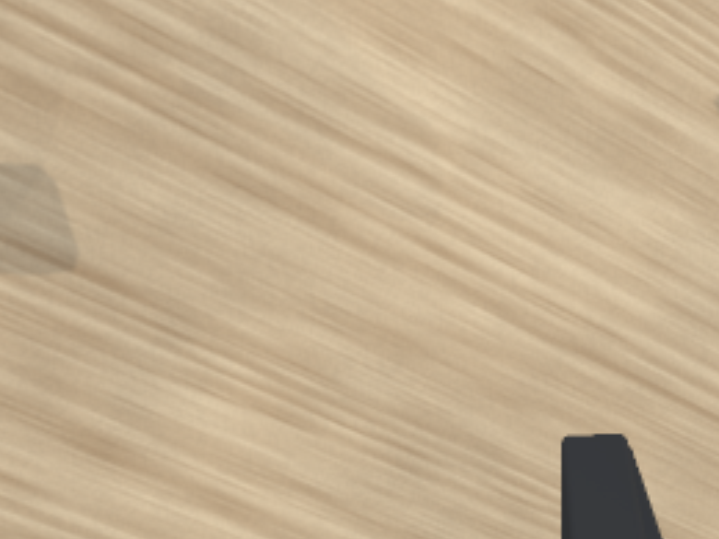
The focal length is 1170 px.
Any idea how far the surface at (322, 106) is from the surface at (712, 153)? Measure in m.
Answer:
About 0.063 meters.
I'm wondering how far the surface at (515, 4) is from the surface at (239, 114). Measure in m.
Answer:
About 0.044 meters.
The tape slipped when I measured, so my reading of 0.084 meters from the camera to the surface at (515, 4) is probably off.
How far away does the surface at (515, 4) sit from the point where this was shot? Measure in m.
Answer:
About 0.176 meters.
